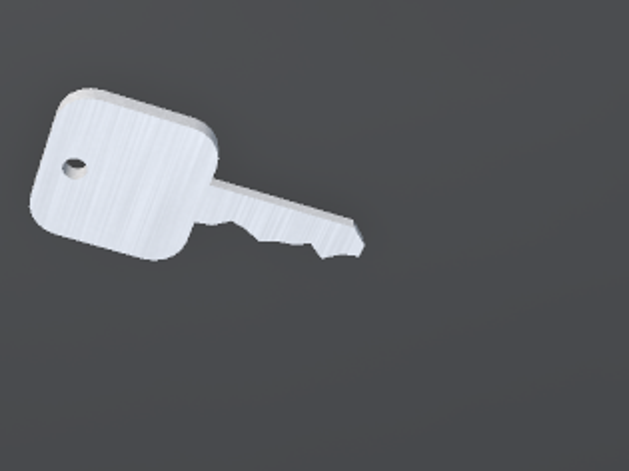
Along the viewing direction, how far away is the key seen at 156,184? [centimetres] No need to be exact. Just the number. 20
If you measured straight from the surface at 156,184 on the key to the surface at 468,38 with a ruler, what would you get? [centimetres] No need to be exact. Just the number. 5
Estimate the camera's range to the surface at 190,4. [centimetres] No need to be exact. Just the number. 18
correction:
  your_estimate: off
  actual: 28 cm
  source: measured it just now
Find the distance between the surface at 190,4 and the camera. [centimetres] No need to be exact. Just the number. 28
